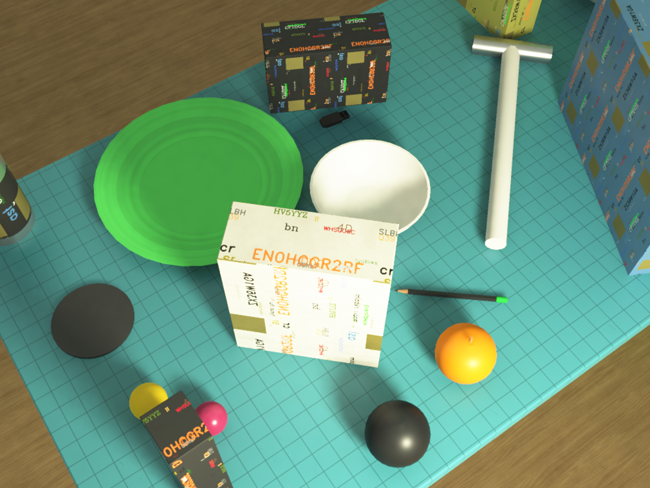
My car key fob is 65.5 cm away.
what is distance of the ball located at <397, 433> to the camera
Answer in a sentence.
The depth of the ball located at <397, 433> is 74 cm.
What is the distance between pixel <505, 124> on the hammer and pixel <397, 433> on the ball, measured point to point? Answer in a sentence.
The 3D distance between pixel <505, 124> on the hammer and pixel <397, 433> on the ball comes to 45.6 cm.
